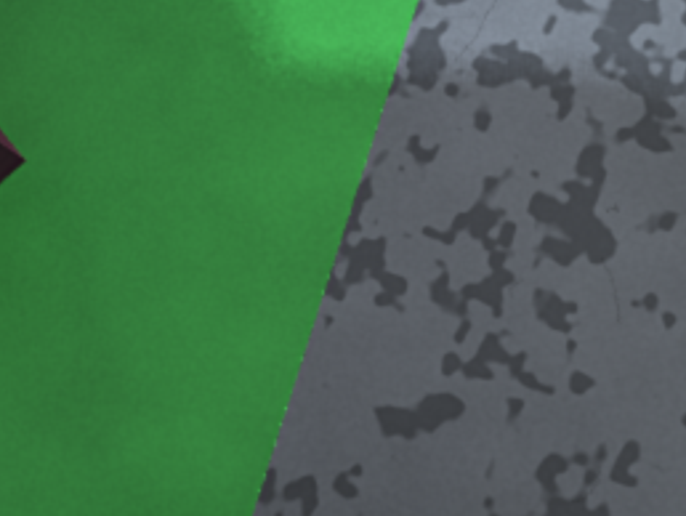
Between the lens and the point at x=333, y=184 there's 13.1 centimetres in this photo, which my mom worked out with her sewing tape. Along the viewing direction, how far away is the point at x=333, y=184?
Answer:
13.1 centimetres
